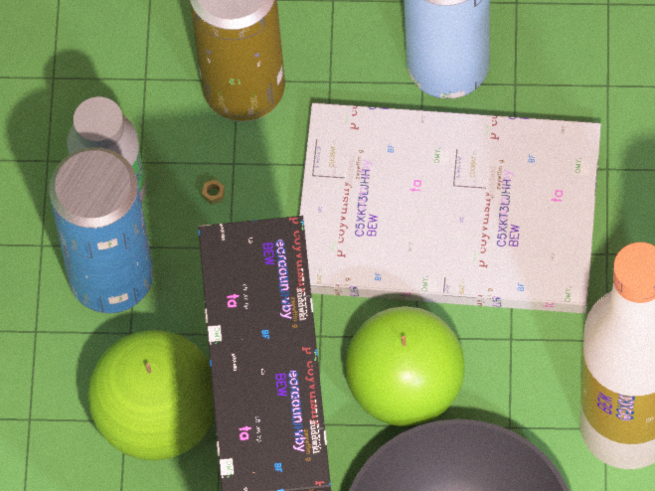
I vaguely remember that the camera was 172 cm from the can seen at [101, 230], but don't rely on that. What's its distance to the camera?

249 cm

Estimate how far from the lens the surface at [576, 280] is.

258 cm

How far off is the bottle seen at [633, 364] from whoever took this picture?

241 cm

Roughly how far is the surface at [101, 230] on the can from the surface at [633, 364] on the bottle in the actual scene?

33 cm

